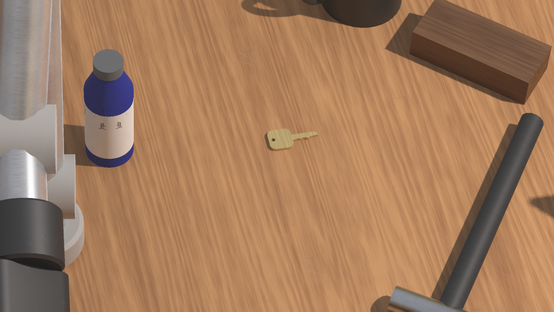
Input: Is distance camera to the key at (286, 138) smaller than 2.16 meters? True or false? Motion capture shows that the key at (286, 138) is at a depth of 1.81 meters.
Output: True.
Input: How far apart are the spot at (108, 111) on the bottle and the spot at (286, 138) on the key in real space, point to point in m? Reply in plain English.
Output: Going straight from the spot at (108, 111) on the bottle to the spot at (286, 138) on the key covers 0.16 meters.
